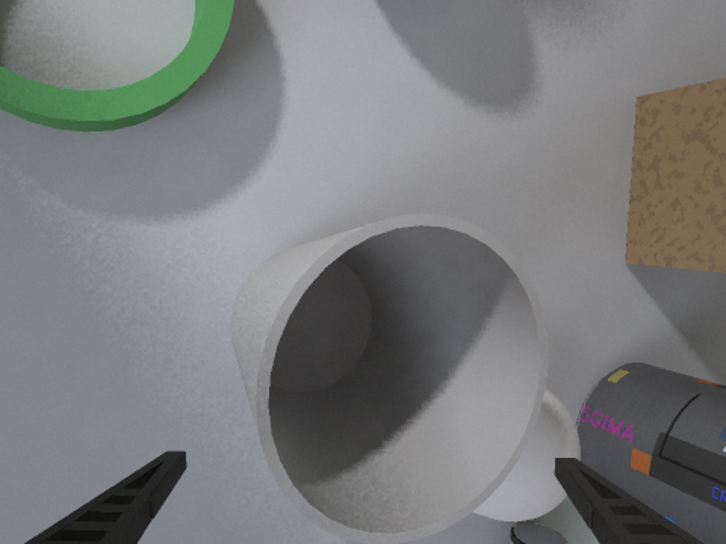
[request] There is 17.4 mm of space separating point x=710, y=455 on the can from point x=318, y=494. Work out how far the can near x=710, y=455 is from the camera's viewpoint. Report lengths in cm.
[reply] Its depth is about 22.9cm.
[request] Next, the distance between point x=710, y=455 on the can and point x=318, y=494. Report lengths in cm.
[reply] 17.4 mm can't be right. It looks like about 17.4cm.
